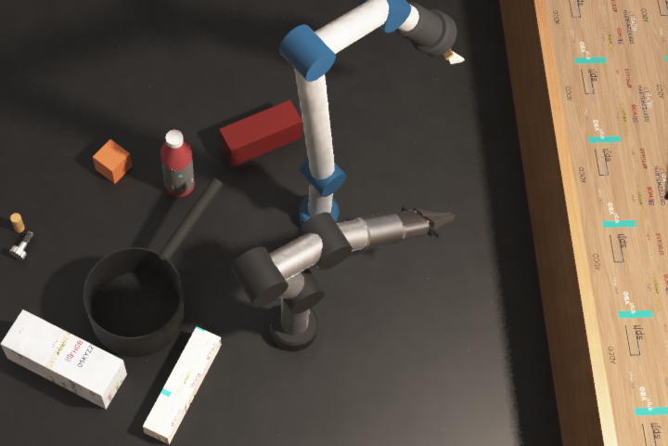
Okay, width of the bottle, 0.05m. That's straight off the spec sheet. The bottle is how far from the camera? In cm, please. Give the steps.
Physical size ≈ 5.0 cm (from the question)
Opposite edges: (162, 164), (192, 162)
Size in pixels = √((192 − 162)² + (164 − 162)²) = 30 px
Focal length ≈ 1270 px
Depth = focal length × physical size / size in pixels = 1270 × 5.0 / 30 = 211.7 cm
